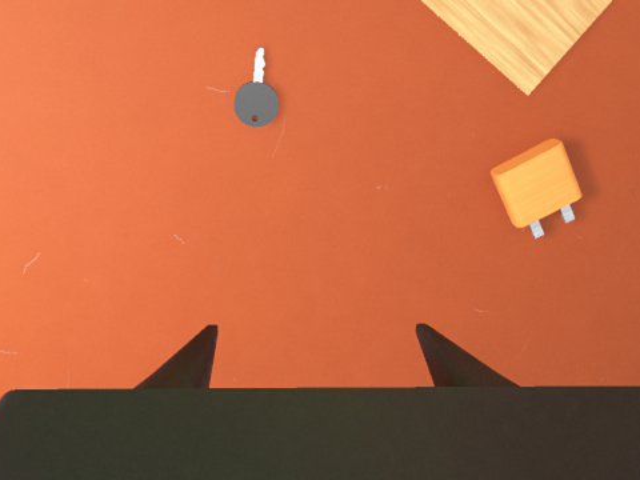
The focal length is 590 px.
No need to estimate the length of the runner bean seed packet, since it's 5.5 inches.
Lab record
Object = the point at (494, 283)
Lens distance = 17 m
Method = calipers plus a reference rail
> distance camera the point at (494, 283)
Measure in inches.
About 17 inches, going by the photo. Is 17 m a typo?
